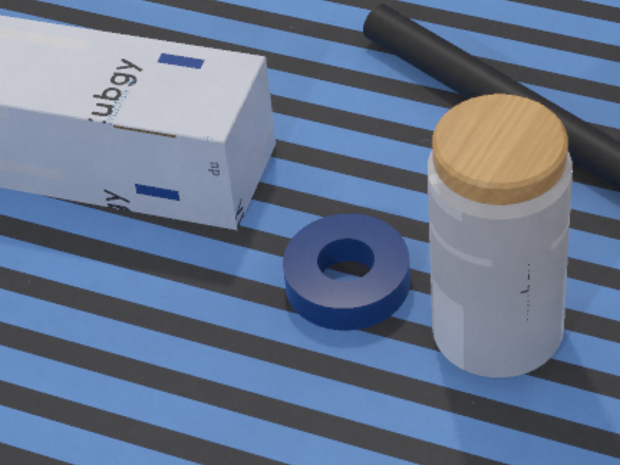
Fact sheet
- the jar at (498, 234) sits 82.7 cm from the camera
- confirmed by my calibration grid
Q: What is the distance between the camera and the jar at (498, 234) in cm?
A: The depth is 82.7 cm.
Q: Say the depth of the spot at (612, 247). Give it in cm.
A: Depth: 97.1 cm.
